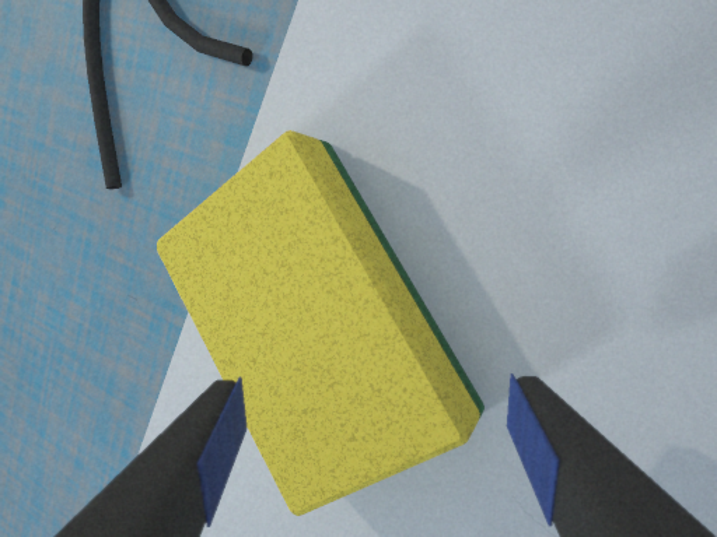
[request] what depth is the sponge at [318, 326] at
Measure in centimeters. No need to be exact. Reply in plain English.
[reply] Somewhere near 14cm.
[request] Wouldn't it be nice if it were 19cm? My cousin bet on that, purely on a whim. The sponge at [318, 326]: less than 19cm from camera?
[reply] Yes
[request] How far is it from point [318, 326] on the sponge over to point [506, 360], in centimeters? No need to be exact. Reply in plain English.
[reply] 5cm or so.
